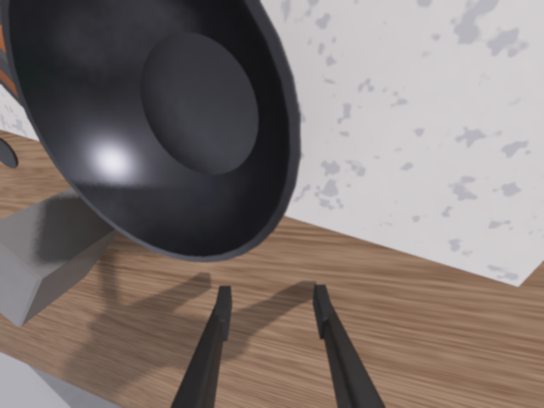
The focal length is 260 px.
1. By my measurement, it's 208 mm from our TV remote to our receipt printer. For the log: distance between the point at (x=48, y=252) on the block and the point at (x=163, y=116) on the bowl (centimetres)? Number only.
9.7
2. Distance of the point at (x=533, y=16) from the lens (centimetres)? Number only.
6.7
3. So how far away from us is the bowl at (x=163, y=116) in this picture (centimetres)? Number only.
11.7
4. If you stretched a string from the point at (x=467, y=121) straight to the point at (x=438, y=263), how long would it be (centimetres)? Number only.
5.9
